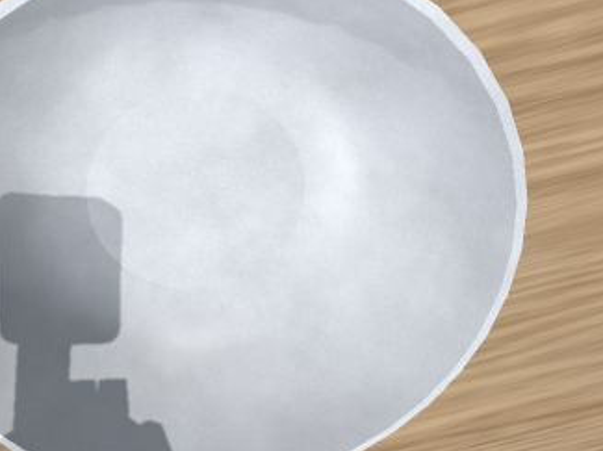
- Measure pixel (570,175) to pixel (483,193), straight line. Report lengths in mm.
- Roughly 76 mm
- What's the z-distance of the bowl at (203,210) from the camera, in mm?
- Roughly 262 mm
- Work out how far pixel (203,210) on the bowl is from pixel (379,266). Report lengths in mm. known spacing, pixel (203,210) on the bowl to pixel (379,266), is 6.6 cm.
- 66 mm
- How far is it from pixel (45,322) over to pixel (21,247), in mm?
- Roughly 29 mm
